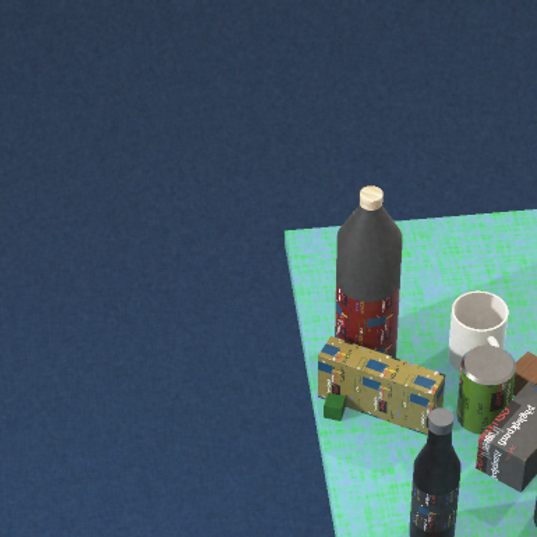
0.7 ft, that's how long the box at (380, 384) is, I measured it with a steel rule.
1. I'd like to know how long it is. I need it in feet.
0.7
